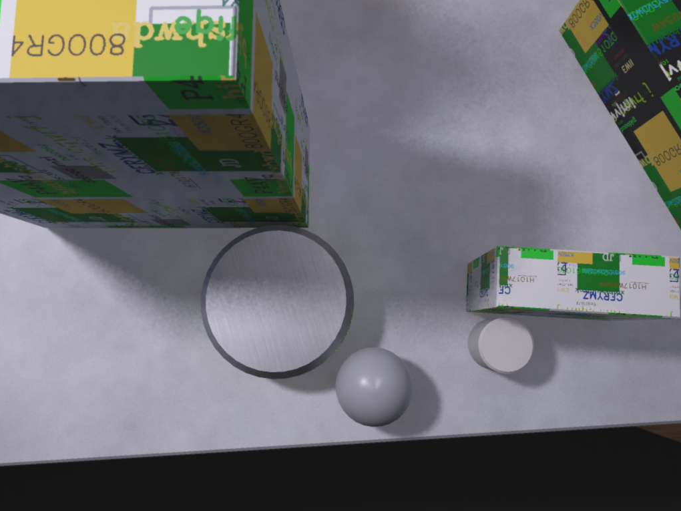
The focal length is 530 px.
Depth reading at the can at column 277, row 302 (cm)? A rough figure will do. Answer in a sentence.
Measured from the camera, the can at column 277, row 302 is 29 centimetres away.

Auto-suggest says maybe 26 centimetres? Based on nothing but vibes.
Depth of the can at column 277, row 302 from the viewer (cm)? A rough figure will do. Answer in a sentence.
Seen from the camera, the can at column 277, row 302 lies at a depth of 29 centimetres.

